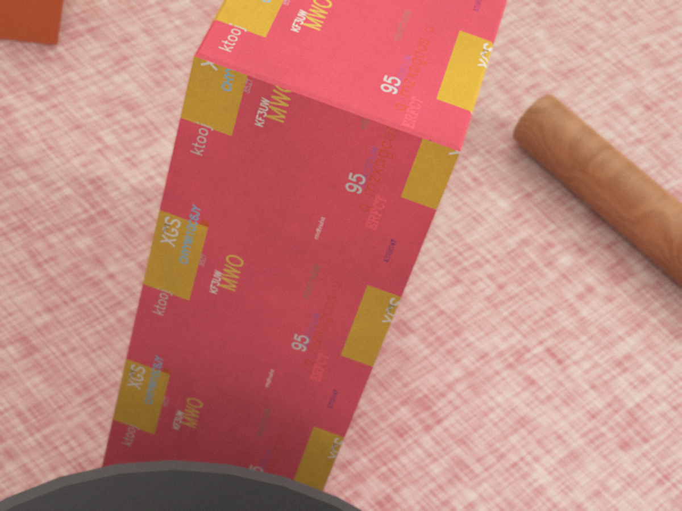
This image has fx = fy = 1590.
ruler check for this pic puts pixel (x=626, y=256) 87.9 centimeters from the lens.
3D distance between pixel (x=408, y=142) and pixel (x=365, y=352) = 9.9 centimeters
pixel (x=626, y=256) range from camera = 87.9 centimeters
